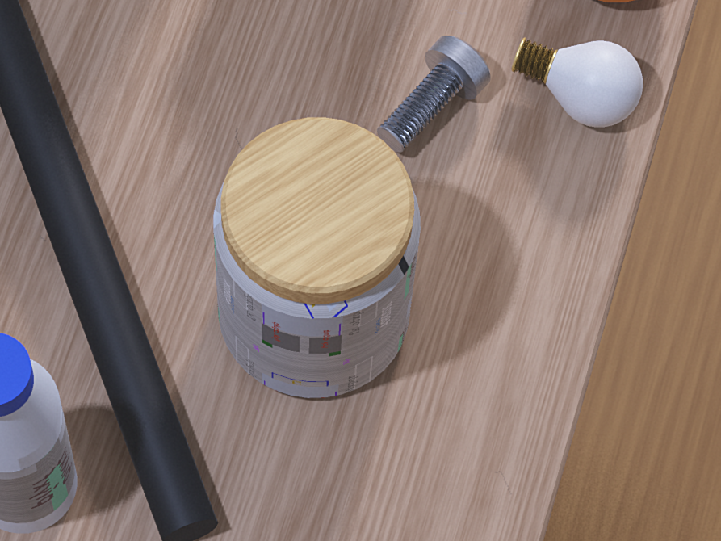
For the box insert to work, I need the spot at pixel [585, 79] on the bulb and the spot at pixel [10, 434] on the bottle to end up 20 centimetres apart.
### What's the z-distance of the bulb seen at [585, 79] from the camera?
About 114.8 centimetres from the camera.

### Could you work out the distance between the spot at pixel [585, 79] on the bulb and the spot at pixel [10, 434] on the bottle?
Looks like 31.7 centimetres.

